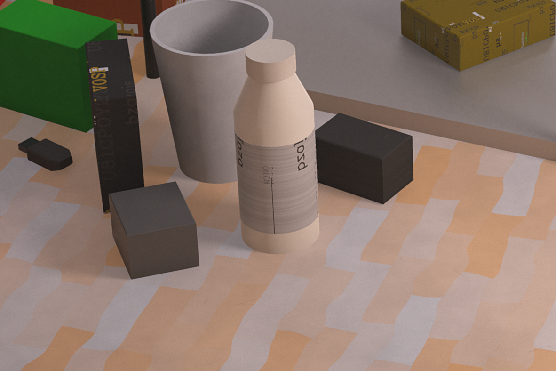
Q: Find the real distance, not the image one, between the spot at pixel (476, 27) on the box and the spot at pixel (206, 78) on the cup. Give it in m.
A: approx. 0.22 m
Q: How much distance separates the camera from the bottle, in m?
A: approx. 1.5 m
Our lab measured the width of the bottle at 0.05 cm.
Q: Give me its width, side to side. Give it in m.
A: I think there's been a mix-up: it looks like 0.05 m, not 0.05 cm.
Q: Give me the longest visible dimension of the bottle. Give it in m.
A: approx. 0.13 m
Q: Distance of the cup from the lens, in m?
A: approx. 1.56 m
